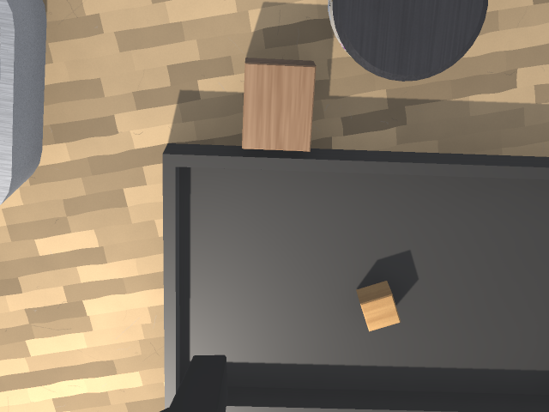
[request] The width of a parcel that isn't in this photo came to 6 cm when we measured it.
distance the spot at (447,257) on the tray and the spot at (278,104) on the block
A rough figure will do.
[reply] 16 cm
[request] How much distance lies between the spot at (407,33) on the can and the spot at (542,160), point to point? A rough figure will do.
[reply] 13 cm
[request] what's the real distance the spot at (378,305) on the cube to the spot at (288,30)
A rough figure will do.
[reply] 18 cm
